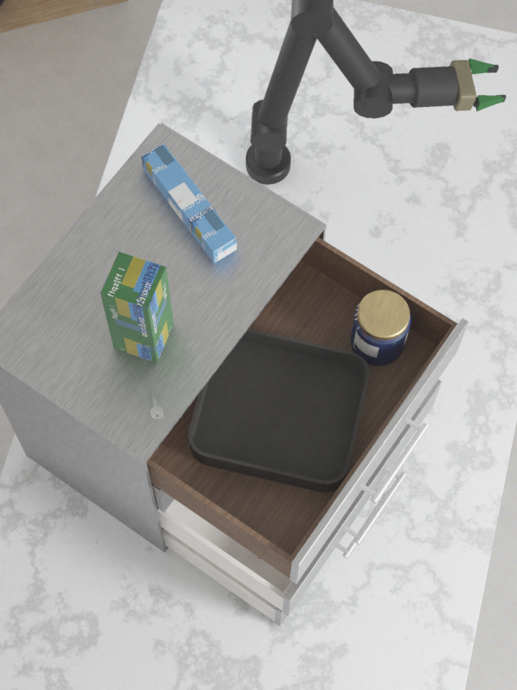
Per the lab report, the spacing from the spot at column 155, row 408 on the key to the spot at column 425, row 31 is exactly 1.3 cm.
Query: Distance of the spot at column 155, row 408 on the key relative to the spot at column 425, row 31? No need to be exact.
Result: 1.3 cm can't be right. It looks like about 1.3 m.
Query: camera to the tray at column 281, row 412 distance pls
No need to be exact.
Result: Around 2.1 m.
